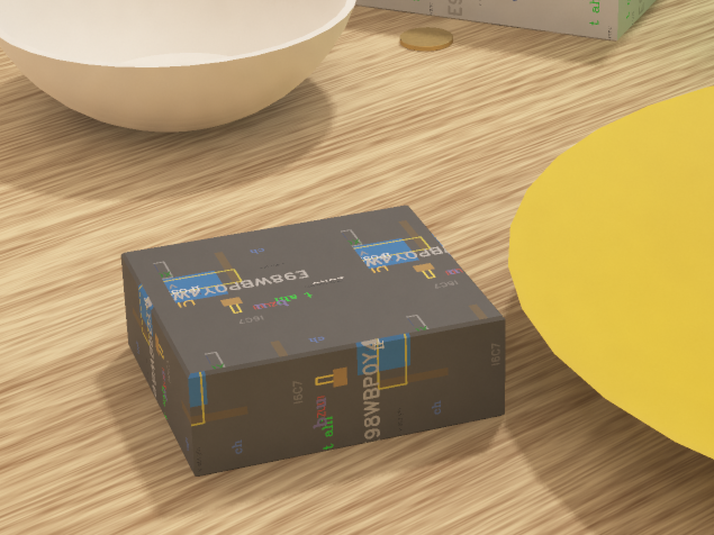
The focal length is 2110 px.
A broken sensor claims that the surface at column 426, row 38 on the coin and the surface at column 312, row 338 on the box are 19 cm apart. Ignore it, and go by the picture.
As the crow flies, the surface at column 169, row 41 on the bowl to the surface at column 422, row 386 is 26.6 cm.
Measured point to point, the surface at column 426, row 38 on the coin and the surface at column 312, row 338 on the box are 26.8 cm apart.
